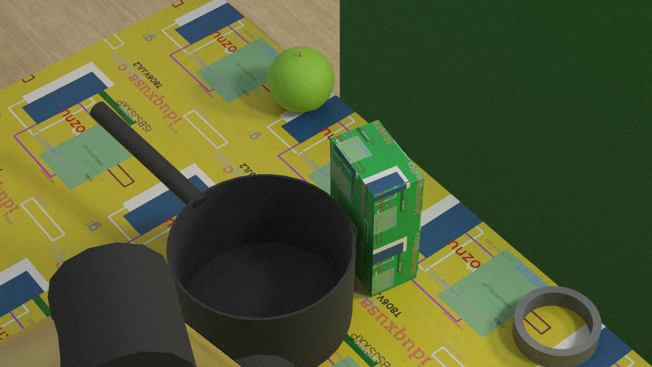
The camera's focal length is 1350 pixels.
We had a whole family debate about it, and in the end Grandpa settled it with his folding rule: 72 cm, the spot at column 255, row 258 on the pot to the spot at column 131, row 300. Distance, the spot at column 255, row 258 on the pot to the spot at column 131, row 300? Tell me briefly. Straight line: 72 cm.
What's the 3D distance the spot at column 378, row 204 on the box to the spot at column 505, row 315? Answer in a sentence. I get 29.6 cm.
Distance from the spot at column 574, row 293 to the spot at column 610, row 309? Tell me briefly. 63.2 cm
